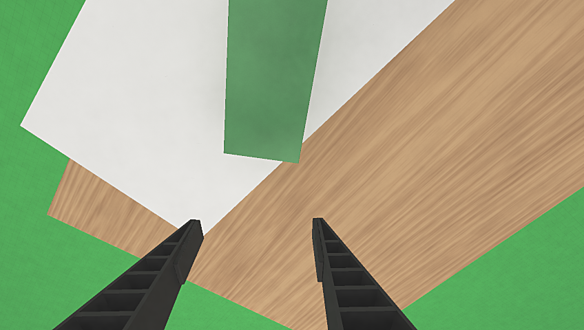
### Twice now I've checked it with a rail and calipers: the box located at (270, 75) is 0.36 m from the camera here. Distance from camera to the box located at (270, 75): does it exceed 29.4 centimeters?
Yes

